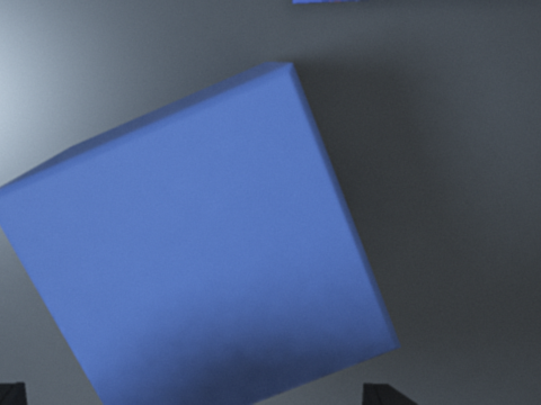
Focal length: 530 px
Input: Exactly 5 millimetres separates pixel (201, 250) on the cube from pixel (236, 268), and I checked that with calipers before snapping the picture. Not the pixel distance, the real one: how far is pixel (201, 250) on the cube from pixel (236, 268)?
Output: 5 millimetres
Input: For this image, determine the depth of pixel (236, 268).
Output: about 67 millimetres
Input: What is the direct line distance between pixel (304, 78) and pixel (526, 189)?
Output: about 51 millimetres
